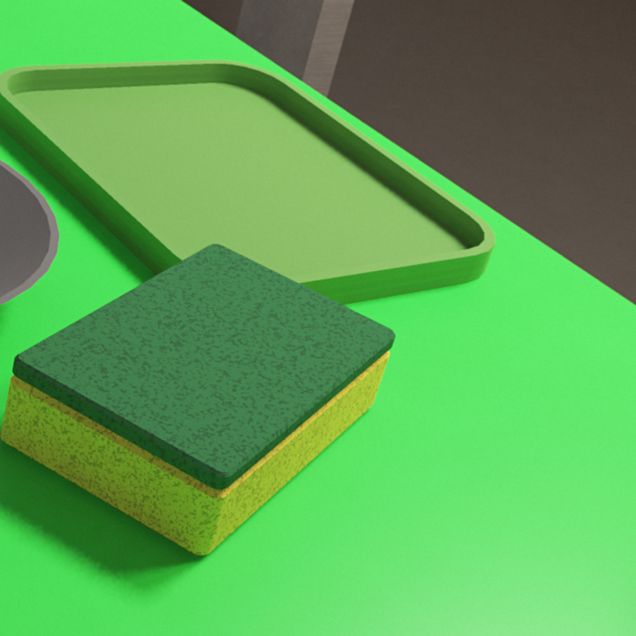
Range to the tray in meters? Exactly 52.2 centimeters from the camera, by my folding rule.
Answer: 0.522
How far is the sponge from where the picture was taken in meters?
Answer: 0.348
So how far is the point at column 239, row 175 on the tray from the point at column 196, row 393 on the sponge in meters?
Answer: 0.189
